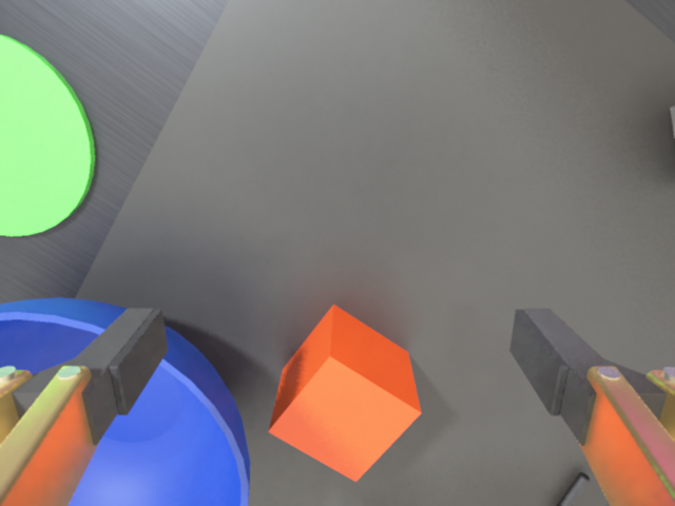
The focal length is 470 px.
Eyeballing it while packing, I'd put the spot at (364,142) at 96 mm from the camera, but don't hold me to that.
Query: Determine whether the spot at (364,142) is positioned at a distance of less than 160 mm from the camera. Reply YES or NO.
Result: NO
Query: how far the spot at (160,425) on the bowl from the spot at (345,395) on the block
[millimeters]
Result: 123 mm
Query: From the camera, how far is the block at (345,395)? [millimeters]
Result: 194 mm
